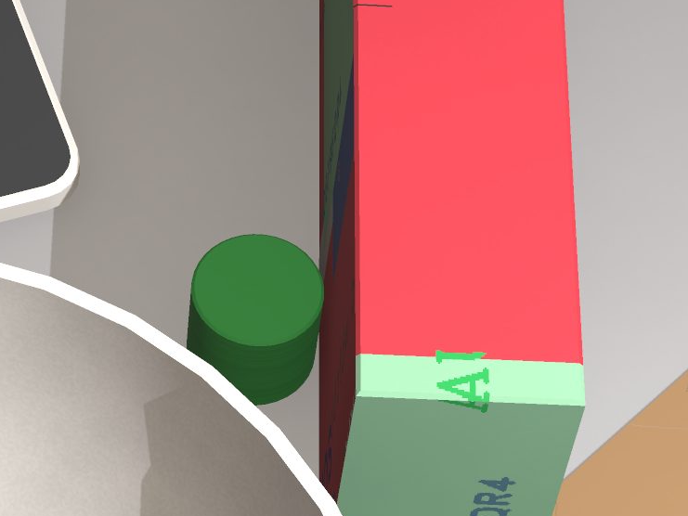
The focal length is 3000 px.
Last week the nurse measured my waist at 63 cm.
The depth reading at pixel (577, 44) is 68 cm.
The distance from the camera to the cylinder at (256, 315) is 61 cm.
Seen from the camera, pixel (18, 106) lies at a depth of 65 cm.
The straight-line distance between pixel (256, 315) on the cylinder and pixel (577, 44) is 12 cm.
